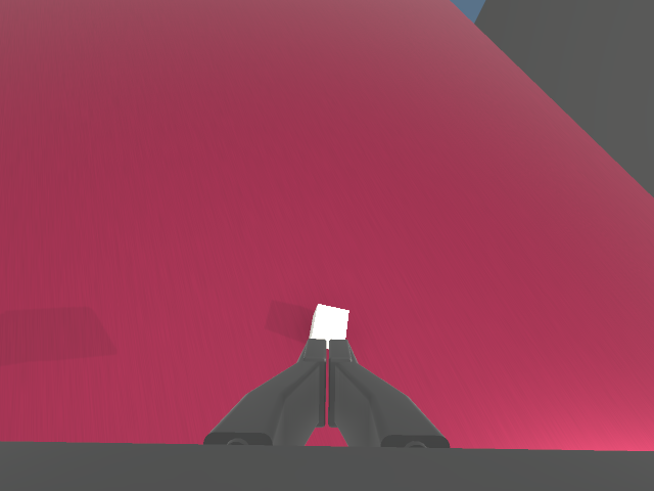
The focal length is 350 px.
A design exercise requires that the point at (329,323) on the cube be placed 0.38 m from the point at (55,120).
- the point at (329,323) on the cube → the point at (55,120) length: 0.291 m
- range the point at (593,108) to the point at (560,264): 0.421 m
